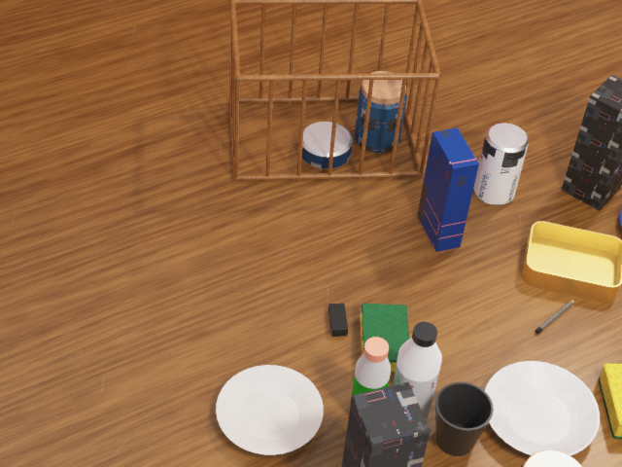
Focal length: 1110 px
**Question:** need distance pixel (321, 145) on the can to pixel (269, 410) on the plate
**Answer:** Approximately 49cm.

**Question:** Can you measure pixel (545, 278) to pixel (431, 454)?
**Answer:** Just about 35cm.

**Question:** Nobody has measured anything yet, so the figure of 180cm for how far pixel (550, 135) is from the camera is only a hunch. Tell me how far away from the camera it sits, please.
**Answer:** It's 189cm away.

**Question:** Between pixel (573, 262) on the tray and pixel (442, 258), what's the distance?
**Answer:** Roughly 20cm.

